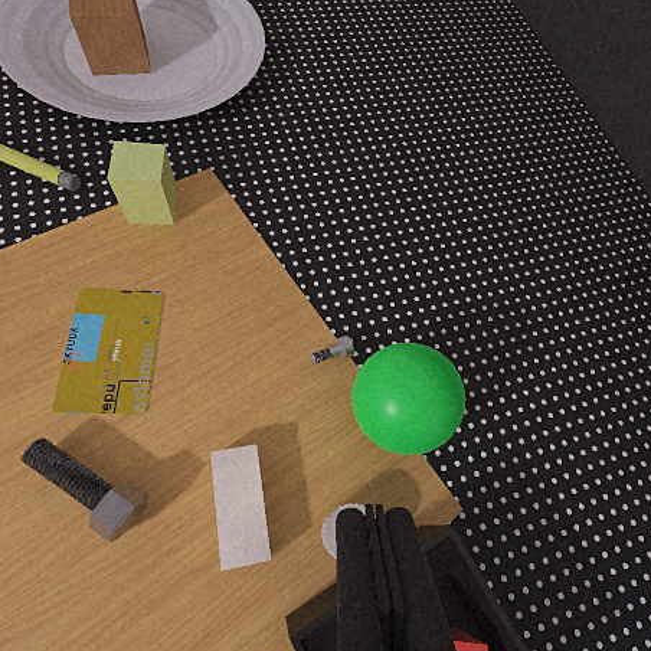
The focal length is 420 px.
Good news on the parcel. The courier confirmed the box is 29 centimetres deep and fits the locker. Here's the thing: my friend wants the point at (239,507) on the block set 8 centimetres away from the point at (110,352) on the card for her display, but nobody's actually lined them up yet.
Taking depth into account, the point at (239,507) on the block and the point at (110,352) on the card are 13 centimetres apart.
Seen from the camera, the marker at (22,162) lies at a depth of 32 centimetres.
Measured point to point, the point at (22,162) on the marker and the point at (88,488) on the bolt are 24 centimetres apart.
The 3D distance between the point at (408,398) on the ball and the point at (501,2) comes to 53 centimetres.
